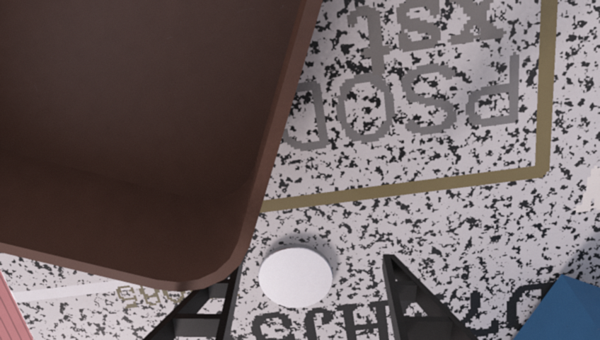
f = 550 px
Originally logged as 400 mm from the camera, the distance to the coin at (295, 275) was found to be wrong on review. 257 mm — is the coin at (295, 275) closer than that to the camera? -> Yep.
